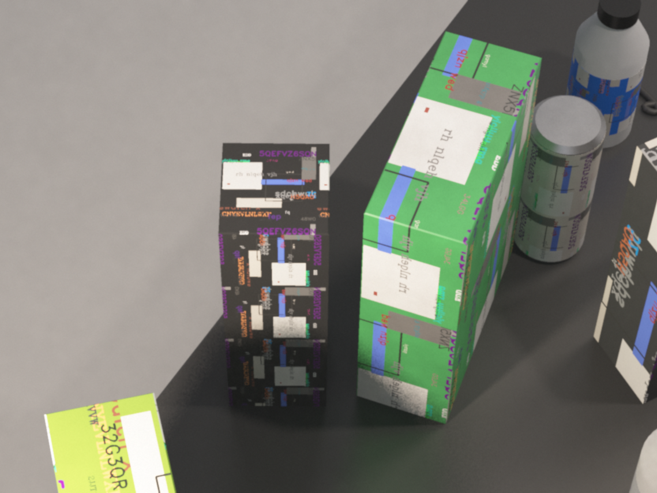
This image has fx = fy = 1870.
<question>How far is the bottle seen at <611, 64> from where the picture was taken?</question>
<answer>Approximately 1364 mm.</answer>
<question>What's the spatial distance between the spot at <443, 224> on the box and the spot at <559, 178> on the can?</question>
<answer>Approximately 186 mm.</answer>
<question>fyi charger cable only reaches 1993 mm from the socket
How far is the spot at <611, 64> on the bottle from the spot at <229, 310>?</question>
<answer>Approximately 358 mm.</answer>
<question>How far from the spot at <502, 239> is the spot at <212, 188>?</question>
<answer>Approximately 1003 mm.</answer>
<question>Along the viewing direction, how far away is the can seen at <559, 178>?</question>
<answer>Approximately 1291 mm.</answer>
